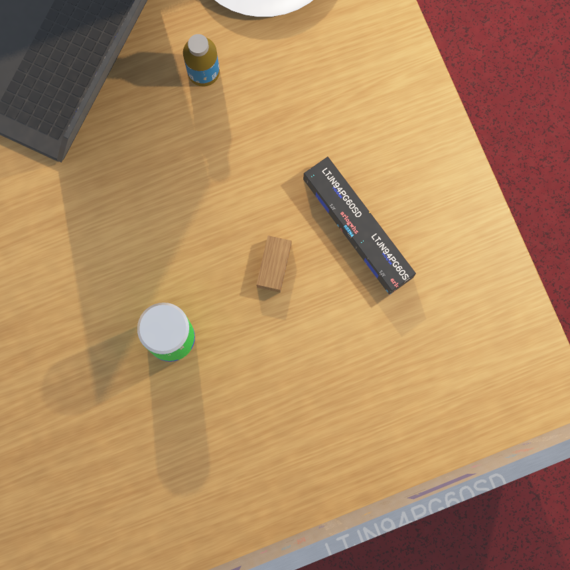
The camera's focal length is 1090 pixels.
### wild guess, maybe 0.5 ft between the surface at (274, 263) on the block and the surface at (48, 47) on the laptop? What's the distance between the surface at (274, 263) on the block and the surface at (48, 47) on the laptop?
1.6 ft

